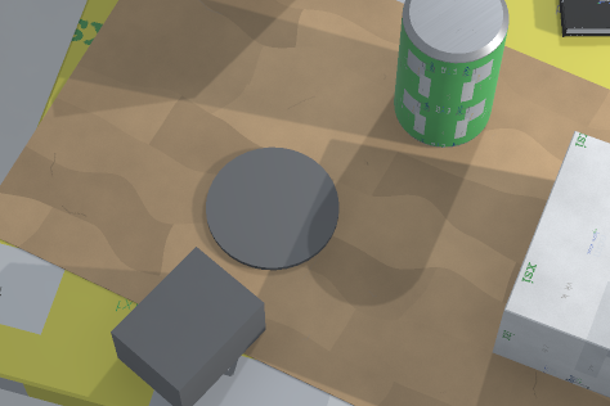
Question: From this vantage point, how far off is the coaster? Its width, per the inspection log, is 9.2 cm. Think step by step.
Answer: Real size = 9.2 cm (given)
Endpoints: (206, 208), (337, 208)
Apparent size = 337 − 206 = 131 px
Focal length ≈ 1740 px
Distance = focal length × real size / apparent size = 1740 × 9.2 / 131 = 122.2 cm
